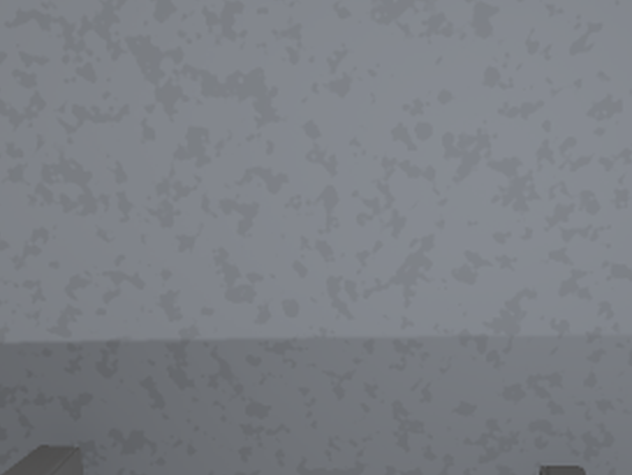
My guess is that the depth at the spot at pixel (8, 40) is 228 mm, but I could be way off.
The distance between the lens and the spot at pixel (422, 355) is 171 mm.
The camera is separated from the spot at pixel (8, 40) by 174 mm.
